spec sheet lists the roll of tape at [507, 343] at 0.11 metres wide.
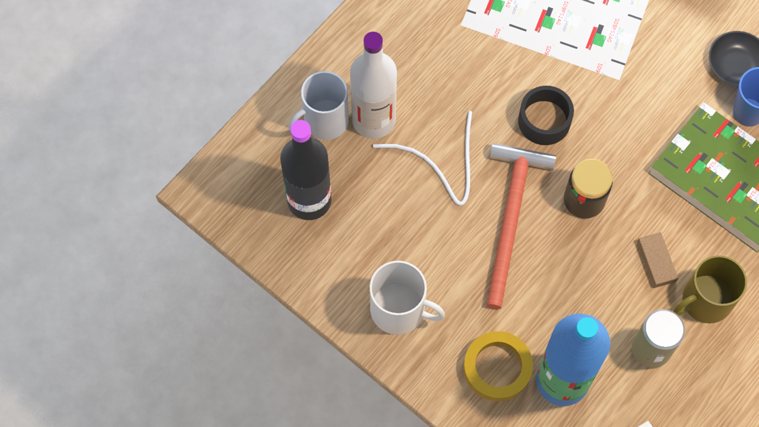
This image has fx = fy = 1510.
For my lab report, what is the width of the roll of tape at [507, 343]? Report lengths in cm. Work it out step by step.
Actual size ≈ 11.0 cm, as given
Answer: 11.0 cm
